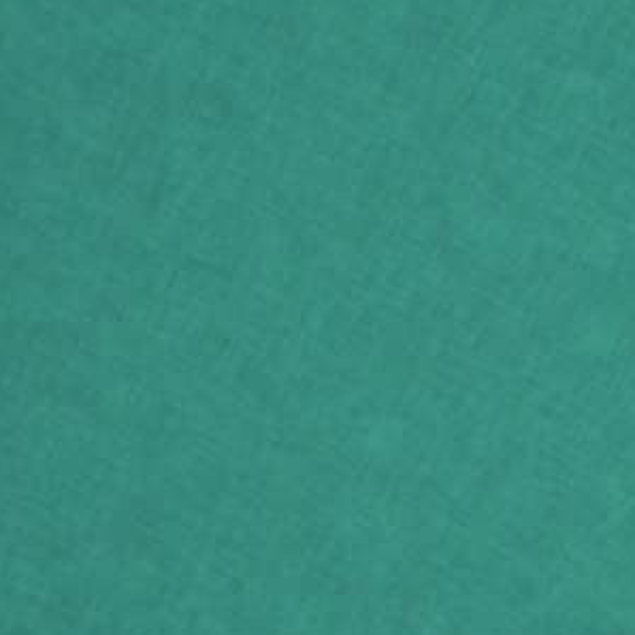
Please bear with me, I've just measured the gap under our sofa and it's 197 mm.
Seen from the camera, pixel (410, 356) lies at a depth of 299 mm.
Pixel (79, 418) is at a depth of 312 mm.
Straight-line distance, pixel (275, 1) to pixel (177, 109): 45 mm.
